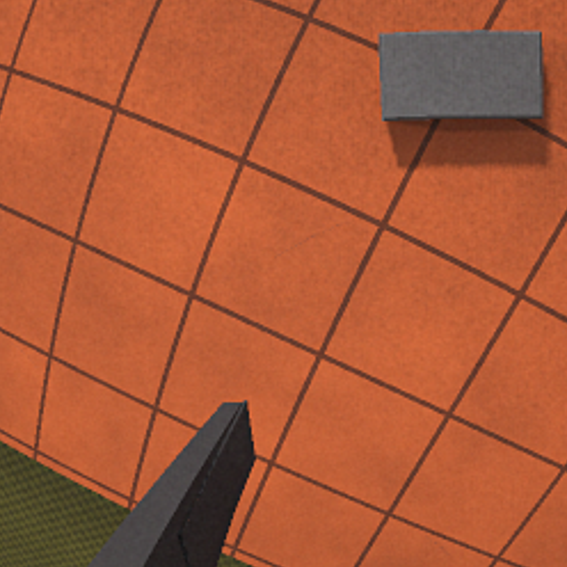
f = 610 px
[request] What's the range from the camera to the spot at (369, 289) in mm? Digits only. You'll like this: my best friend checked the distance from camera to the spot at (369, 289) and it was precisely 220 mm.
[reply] 220
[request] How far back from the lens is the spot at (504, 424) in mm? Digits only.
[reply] 221
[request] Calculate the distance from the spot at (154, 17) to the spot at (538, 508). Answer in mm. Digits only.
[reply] 251
